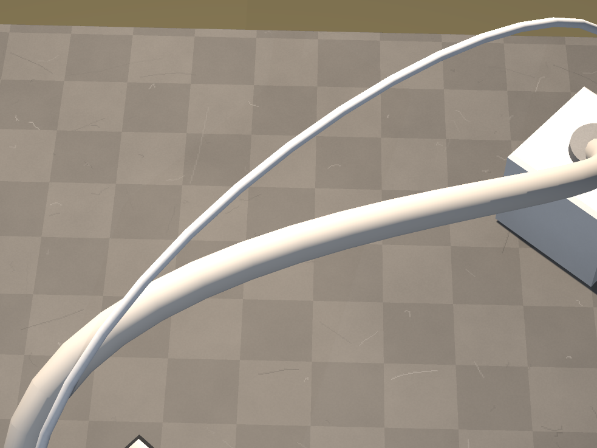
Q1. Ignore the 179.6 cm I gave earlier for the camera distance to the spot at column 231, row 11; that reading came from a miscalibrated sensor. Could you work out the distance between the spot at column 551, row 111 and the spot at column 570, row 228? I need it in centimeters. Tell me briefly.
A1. That's roughly 10.1 cm.

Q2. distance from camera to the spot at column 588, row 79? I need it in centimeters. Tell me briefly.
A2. The depth is 79.1 cm.

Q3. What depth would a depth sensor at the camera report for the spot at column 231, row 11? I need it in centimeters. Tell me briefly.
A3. Looks like 199.7 cm.

